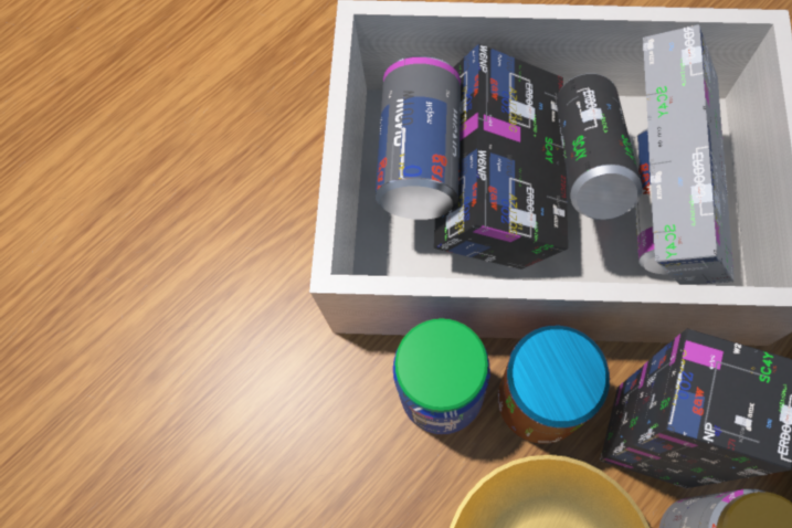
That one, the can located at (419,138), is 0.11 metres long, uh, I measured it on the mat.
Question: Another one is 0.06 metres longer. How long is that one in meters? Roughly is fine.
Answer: 0.17

